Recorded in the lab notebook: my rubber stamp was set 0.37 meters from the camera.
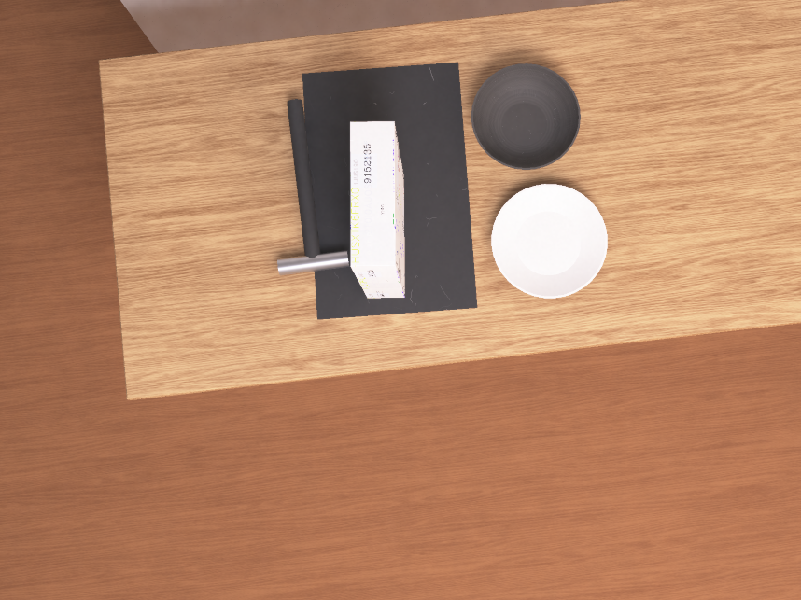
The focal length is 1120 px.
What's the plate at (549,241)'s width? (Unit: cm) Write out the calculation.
Distance: about 175.7 cm
Endpoints: (492, 240), (607, 240)
Apparent size = 607 - 492 = 115 px
Actual size = distance * apparent size / focal length = 175.7 * 115 / 1120 = 18.0 cm
